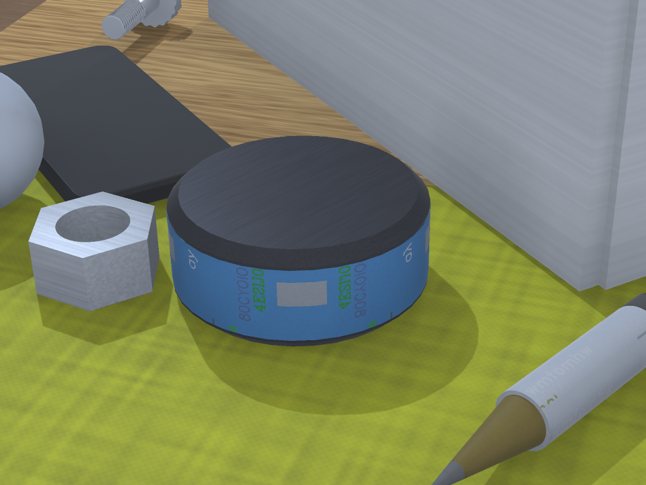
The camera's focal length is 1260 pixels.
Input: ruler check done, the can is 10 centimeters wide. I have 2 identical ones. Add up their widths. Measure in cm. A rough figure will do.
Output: 20
